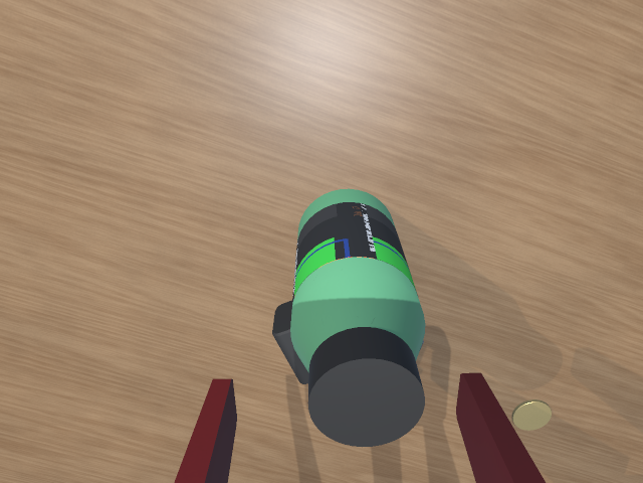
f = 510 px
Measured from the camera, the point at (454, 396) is 26.3 cm away.
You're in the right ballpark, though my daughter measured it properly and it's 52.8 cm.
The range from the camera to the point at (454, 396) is 52.8 cm.
